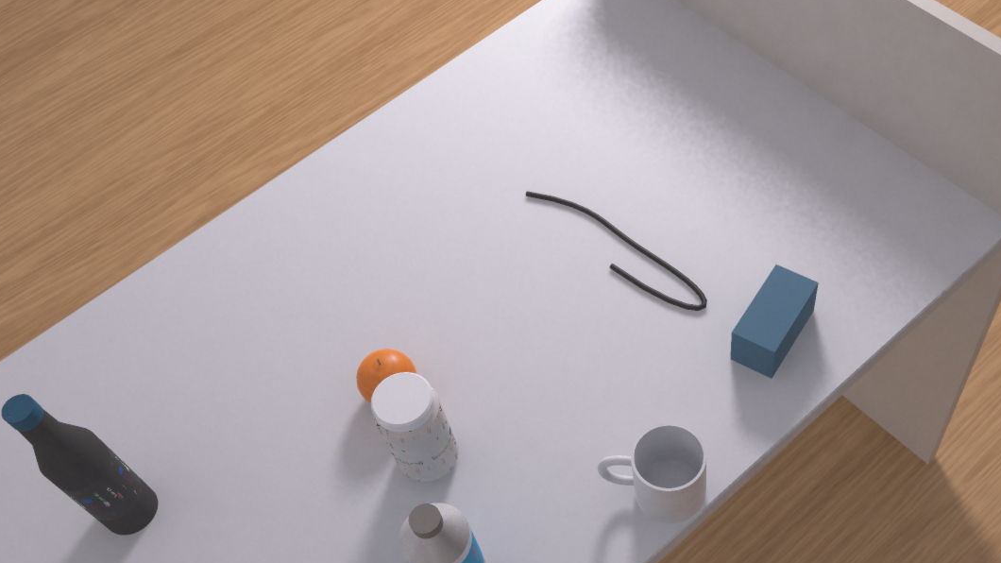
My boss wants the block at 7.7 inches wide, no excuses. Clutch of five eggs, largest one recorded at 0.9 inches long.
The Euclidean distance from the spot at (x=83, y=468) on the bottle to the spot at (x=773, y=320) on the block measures 28.4 inches.
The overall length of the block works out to 4.7 inches.
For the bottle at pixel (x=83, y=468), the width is 2.3 inches.
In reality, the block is 2.4 inches wide.
